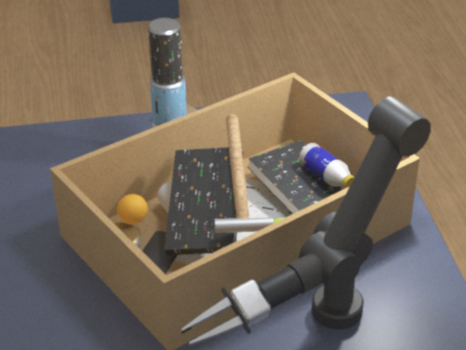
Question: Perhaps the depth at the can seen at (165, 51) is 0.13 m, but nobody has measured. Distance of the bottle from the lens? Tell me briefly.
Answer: I'd say 2.04 m.

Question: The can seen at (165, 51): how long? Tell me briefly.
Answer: It's 0.13 m long.

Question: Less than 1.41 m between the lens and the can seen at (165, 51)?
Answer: no

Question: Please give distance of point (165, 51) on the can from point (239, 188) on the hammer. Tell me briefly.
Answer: Somewhere around 0.33 m.

